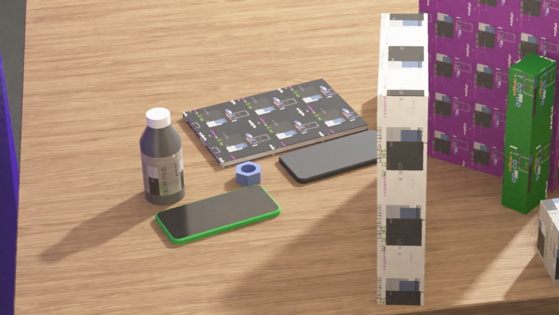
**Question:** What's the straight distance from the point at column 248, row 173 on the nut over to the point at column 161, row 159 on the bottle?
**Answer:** 0.4 ft

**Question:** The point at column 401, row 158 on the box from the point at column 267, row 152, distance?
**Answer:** 1.4 ft

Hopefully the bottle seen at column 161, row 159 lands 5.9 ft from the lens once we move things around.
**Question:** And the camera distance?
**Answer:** 6.2 ft

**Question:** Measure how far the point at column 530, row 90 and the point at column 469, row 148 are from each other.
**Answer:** 0.6 ft

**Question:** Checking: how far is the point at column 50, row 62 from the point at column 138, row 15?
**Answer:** 0.6 ft

